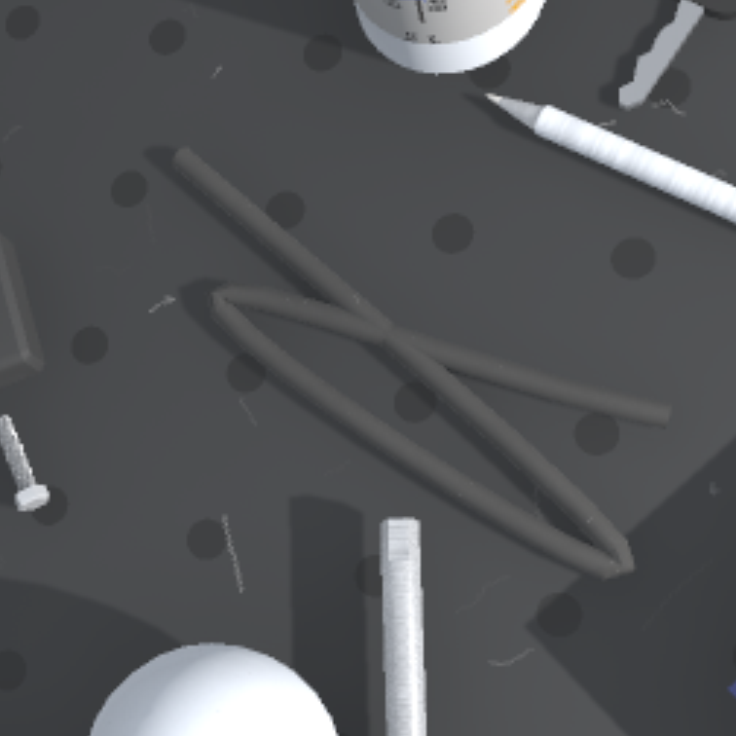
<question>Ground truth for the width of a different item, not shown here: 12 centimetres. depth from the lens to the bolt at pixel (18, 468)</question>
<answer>I'd estimate 32.8 centimetres.</answer>
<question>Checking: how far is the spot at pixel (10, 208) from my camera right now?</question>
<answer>Close to 35.4 centimetres.</answer>
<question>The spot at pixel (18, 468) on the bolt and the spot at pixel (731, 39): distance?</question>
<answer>Estimated: 20.3 centimetres.</answer>
